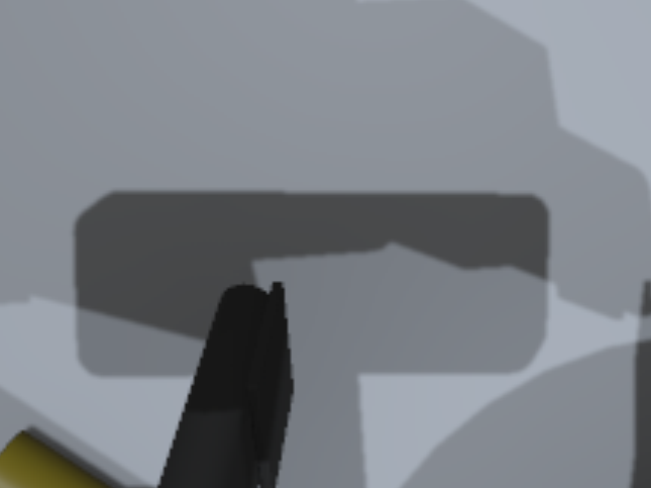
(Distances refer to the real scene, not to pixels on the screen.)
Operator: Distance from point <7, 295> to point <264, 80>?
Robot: My estimate is 0.055 m.
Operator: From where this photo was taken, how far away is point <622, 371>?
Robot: 0.143 m.
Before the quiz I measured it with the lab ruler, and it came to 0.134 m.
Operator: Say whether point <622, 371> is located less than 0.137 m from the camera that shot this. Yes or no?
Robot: Yes.
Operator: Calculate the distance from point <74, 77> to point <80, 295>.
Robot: It comes to 0.034 m.
